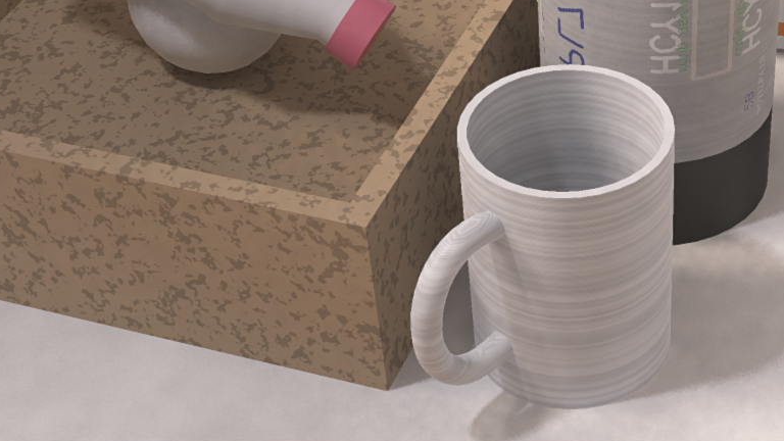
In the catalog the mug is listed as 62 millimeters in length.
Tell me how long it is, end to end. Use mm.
62 millimeters

